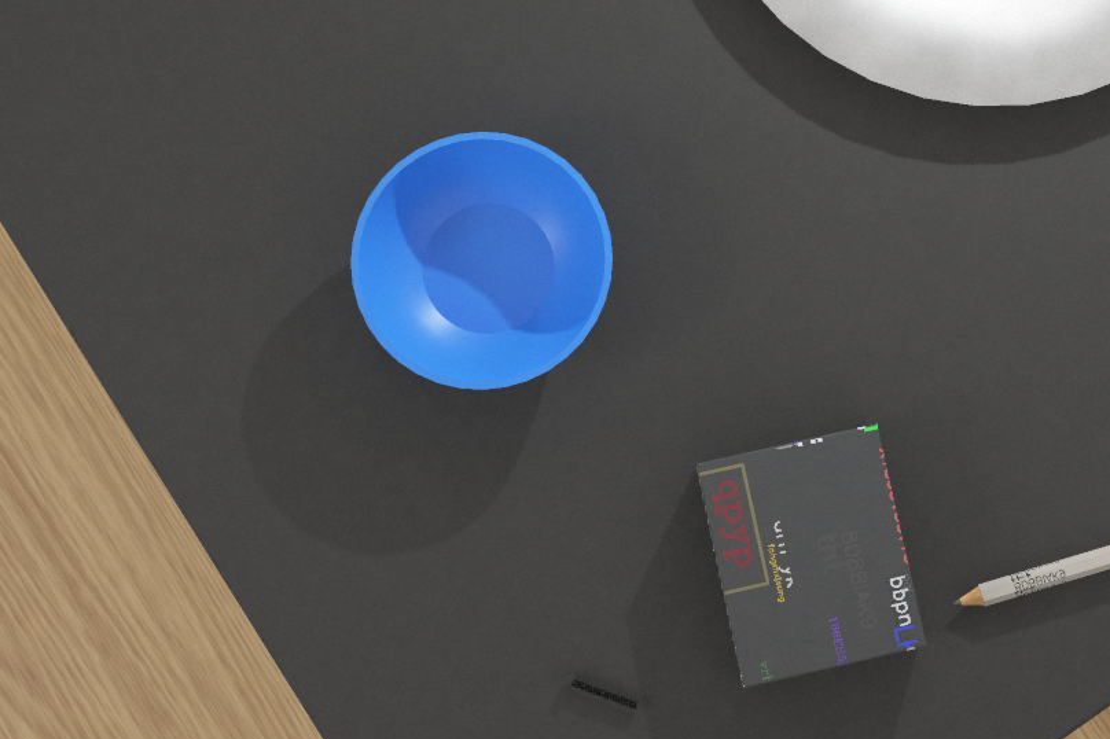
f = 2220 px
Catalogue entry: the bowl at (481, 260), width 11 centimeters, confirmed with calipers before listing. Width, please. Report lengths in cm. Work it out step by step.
Real size ~ 11.0 cm, as given
There's nothing to calculate: the width is 11.0 cm.
